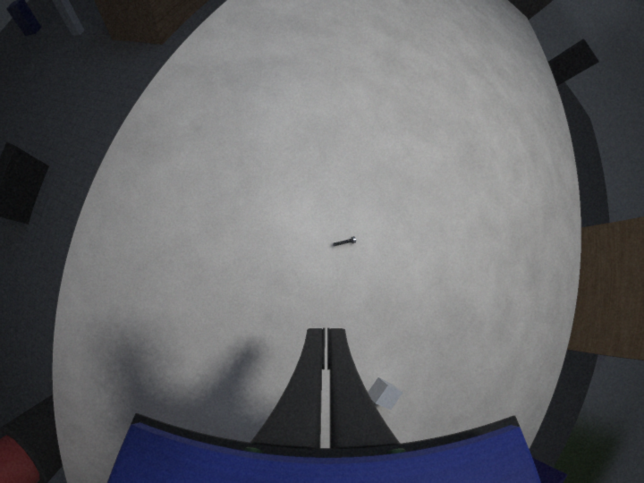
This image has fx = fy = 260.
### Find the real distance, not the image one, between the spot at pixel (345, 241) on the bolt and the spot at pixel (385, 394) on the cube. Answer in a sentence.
From the spot at pixel (345, 241) on the bolt to the spot at pixel (385, 394) on the cube it is 12.9 cm.

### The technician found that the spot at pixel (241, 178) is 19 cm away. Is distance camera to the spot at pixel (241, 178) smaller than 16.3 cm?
no

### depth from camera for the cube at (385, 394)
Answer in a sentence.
The distance between the lens and the cube at (385, 394) is 18 cm.

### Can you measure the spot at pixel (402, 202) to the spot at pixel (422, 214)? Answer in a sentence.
Taking depth into account, the spot at pixel (402, 202) and the spot at pixel (422, 214) are 2.3 cm apart.

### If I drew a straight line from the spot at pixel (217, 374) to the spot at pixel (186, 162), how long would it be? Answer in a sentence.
From the spot at pixel (217, 374) to the spot at pixel (186, 162) it is 16.9 cm.

